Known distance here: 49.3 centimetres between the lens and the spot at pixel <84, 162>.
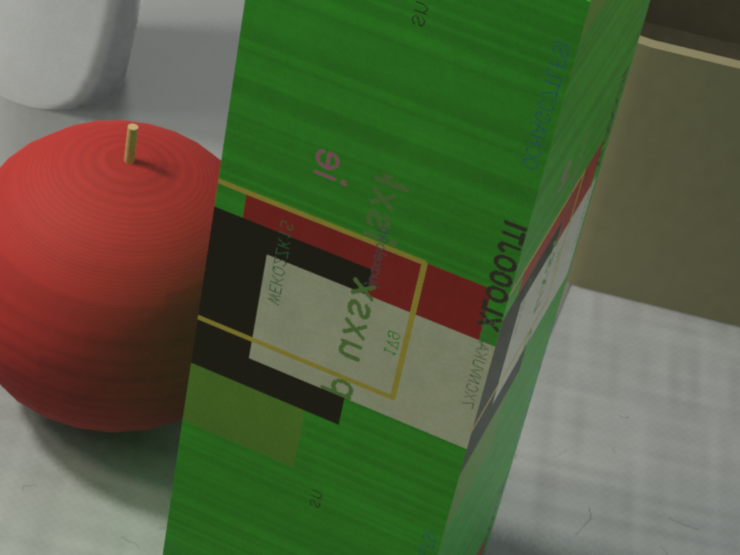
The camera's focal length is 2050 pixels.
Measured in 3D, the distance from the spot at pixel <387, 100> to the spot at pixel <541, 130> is 2.9 centimetres.
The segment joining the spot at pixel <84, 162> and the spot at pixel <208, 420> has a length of 9 centimetres.
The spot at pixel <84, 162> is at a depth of 49.3 centimetres.
